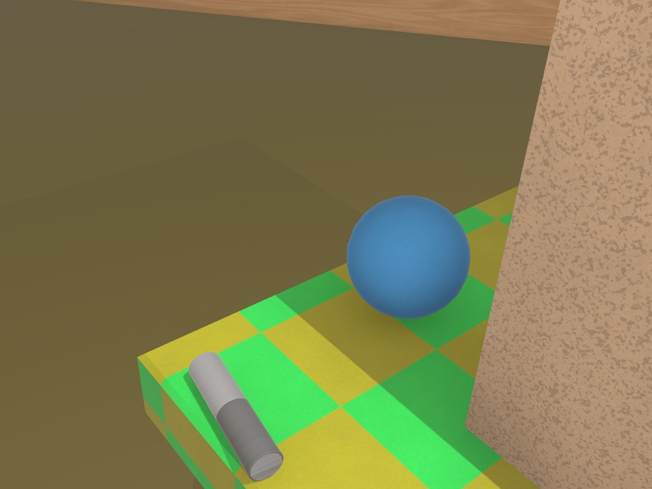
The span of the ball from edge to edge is 4.1 centimetres.
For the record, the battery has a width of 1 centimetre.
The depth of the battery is 18.8 centimetres.
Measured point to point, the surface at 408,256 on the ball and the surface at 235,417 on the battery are 7.2 centimetres apart.
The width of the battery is 1 centimetre.
